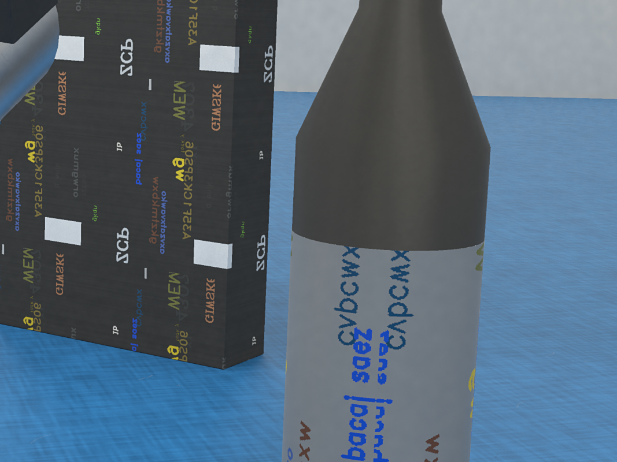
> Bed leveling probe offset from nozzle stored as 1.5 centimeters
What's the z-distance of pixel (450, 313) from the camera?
49 centimeters
